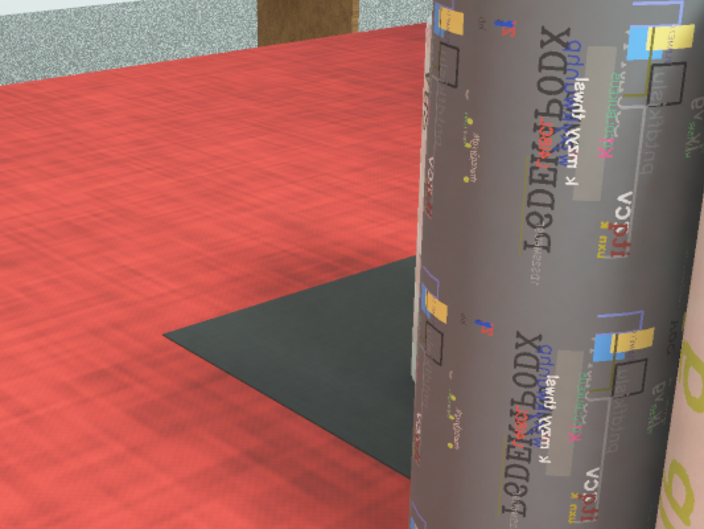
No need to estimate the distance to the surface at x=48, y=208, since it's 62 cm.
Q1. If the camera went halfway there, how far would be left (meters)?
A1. Going by the figure you gave, it's 0.31 metres.

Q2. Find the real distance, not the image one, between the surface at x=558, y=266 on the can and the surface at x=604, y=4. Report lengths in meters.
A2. 0.057 metres

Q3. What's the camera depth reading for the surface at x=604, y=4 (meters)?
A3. The camera is 0.232 metres from the surface at x=604, y=4.

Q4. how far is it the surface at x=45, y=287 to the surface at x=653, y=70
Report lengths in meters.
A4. I get 0.345 metres.

